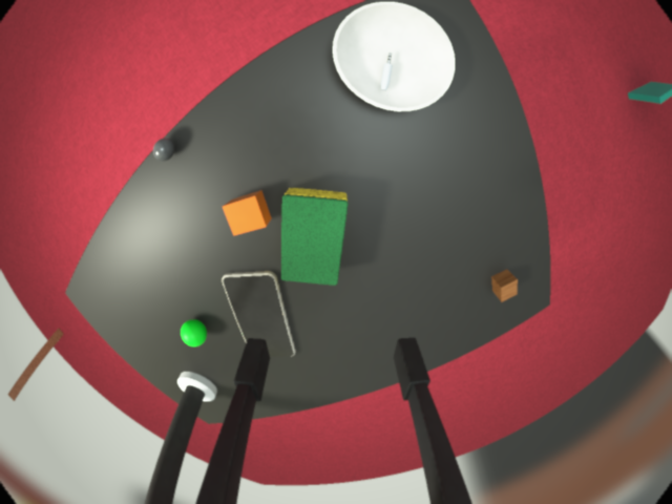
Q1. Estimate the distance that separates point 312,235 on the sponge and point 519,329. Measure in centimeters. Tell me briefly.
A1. 177.1 centimeters

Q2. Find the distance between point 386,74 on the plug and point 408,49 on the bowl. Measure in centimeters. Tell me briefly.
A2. 4.3 centimeters

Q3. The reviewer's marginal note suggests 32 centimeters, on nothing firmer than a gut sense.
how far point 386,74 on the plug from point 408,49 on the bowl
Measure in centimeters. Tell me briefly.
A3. 4.3 centimeters

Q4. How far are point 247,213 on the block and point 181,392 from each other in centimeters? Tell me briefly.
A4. Roughly 53.5 centimeters in a straight line.

